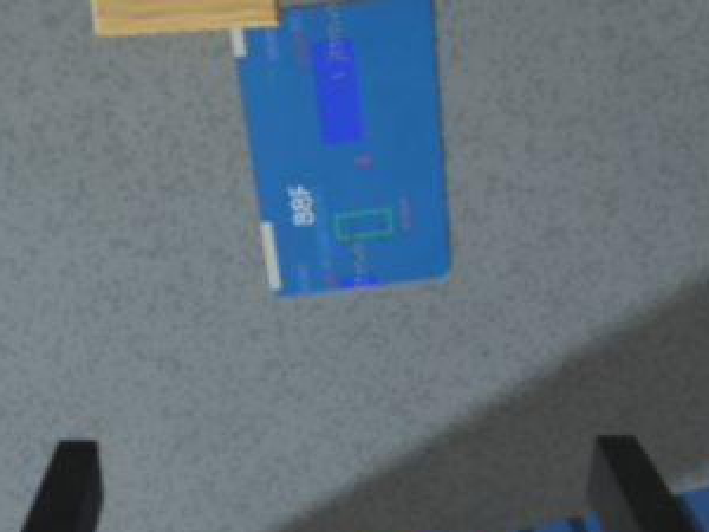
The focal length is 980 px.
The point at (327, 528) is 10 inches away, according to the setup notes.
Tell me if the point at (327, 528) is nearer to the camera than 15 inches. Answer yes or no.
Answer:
Yes
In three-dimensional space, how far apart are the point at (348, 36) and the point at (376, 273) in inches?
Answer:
2
